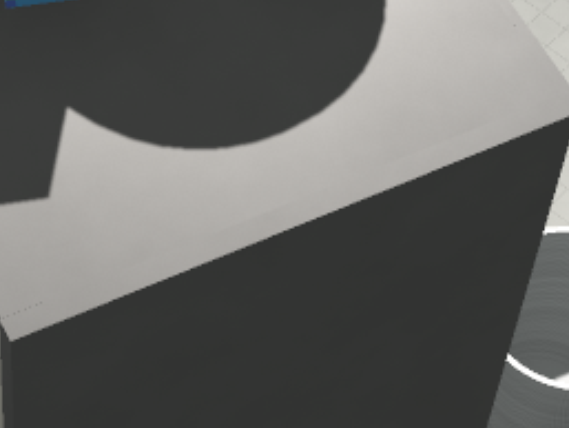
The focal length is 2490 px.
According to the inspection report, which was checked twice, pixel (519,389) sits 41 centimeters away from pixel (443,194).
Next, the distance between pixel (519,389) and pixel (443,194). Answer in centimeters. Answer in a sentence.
It's 41 centimeters.
